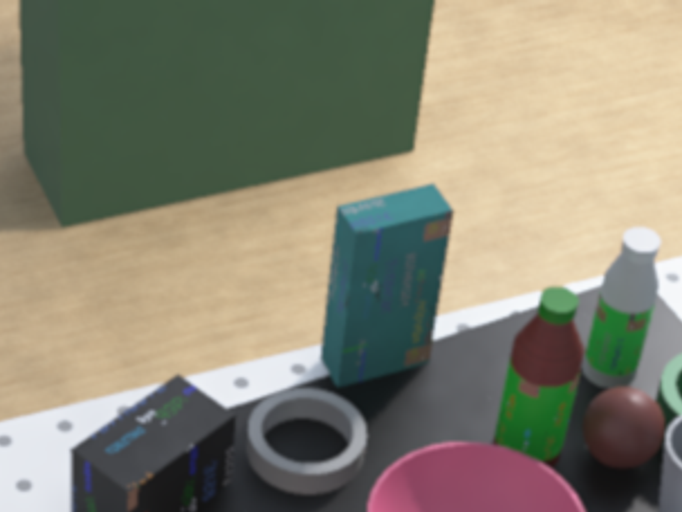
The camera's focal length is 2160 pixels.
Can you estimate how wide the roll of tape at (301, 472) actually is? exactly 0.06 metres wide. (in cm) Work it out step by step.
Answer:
Actual size ≈ 6.0 cm (from the question)
Answer: 6.0 cm
